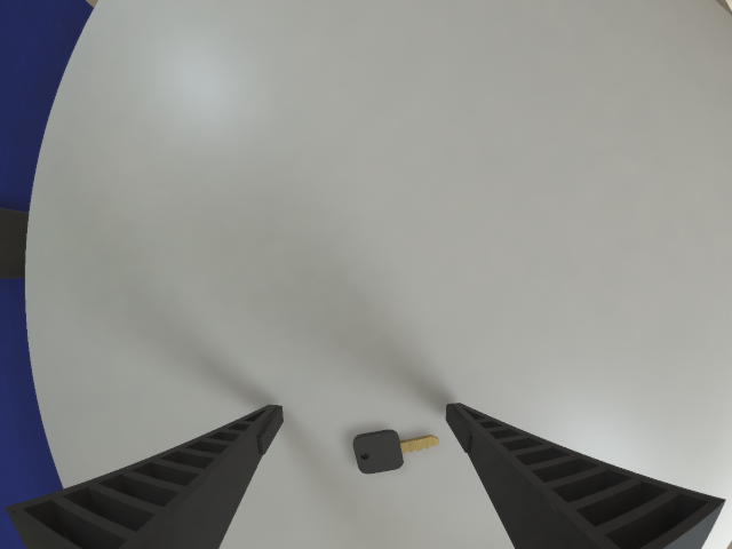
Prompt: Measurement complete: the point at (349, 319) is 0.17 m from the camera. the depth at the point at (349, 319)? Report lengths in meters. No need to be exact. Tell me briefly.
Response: The camera is 0.17 m from the point at (349, 319).

